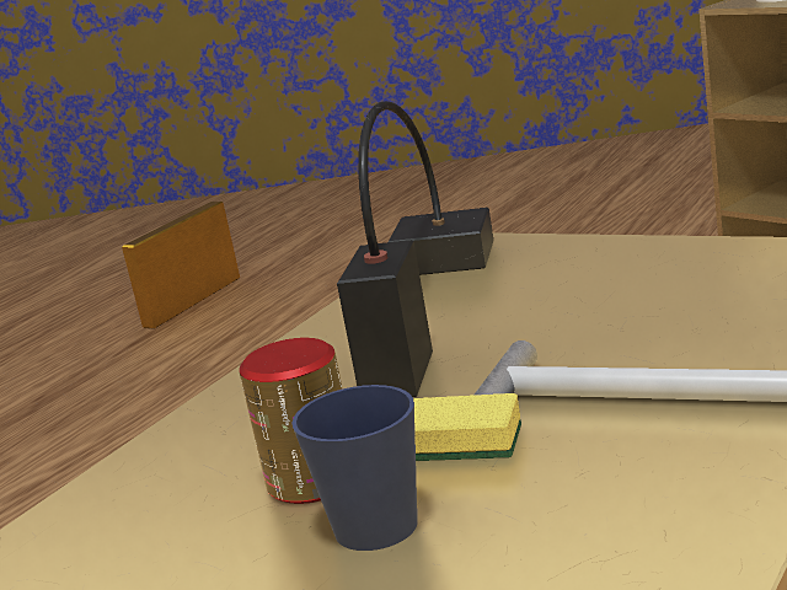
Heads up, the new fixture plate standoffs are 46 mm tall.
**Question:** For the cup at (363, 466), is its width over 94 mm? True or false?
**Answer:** False.

